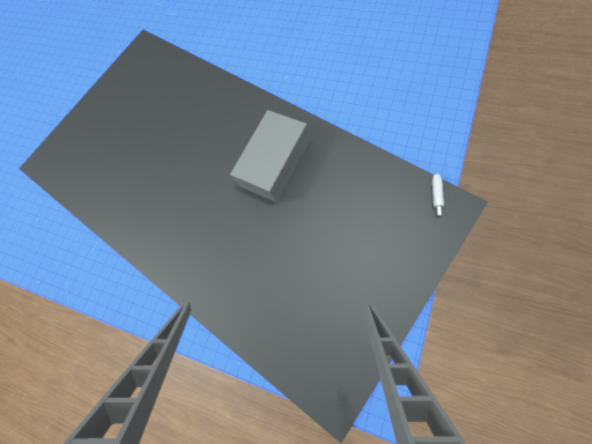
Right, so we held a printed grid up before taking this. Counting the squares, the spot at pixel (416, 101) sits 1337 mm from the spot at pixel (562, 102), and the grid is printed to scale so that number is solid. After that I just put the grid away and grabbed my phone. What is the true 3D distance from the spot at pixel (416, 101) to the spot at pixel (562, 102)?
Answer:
1337 mm.
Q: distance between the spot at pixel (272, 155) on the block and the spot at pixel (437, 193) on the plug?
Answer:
225 mm.
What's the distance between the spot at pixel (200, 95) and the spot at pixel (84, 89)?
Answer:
243 mm.
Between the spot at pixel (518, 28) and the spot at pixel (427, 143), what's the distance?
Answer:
1566 mm.
